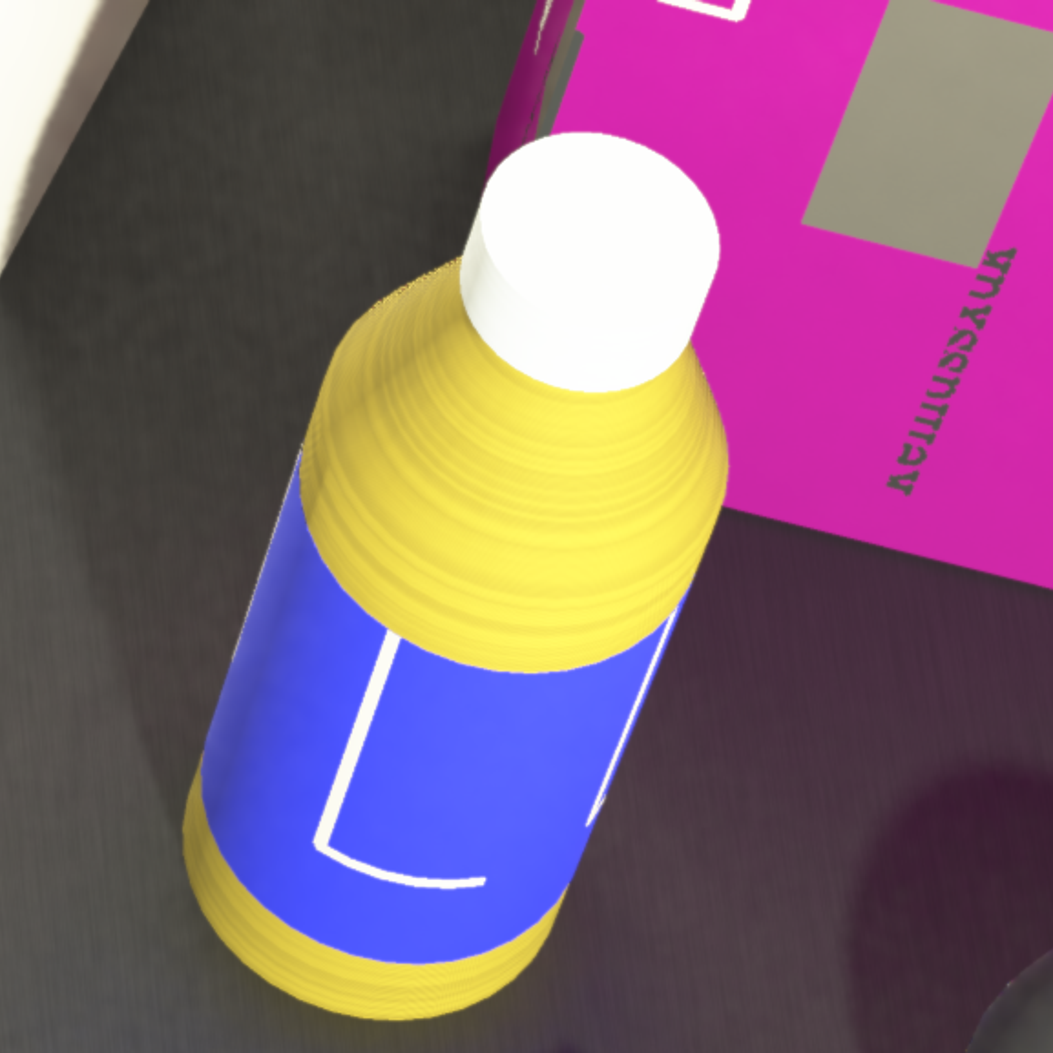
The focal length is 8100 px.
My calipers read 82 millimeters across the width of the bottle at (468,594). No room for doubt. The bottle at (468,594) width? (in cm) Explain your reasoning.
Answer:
True span: about 8.2 cm (your figure)
Answer: 8.2 cm
